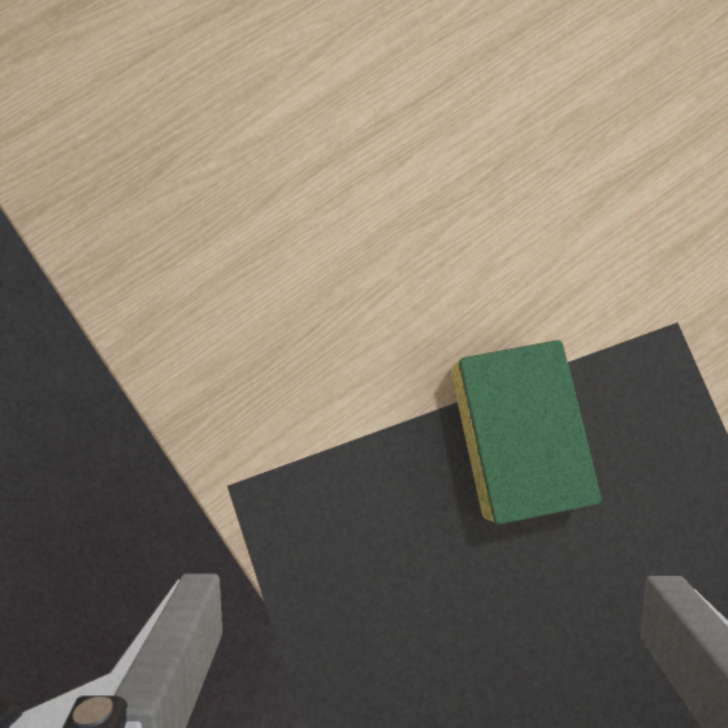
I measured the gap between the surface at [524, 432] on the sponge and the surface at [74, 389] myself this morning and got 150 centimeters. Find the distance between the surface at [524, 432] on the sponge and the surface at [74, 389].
150 centimeters
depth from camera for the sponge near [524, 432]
51.8 centimeters
